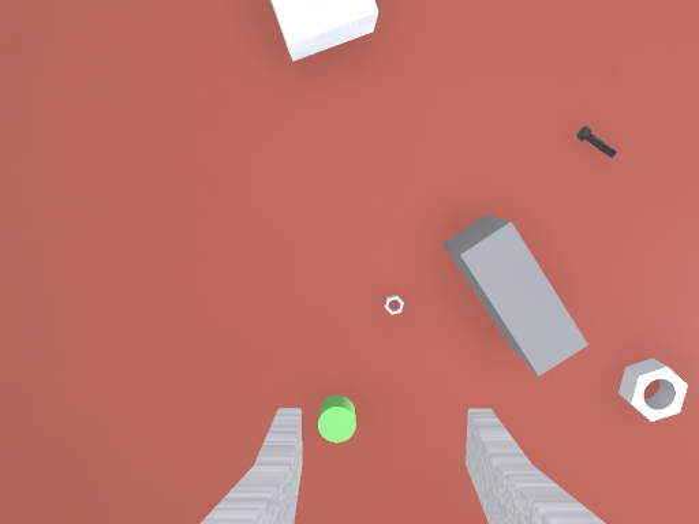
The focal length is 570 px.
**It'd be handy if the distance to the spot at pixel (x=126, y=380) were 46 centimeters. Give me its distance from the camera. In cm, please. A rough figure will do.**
44

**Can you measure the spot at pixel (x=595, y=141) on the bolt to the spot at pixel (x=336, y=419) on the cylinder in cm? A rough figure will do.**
28

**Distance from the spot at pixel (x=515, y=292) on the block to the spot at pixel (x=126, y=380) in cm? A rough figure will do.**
30

